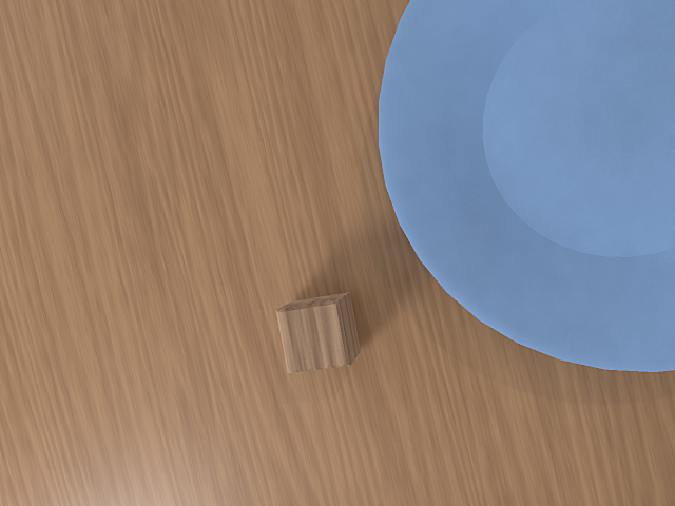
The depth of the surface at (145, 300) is 24 cm.
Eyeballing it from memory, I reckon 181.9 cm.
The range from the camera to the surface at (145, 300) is 24 cm.
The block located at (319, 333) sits 19.9 cm from the camera.
